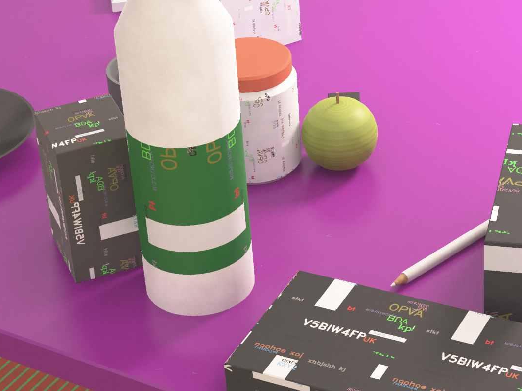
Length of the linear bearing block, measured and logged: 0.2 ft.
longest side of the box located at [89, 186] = 0.5 ft
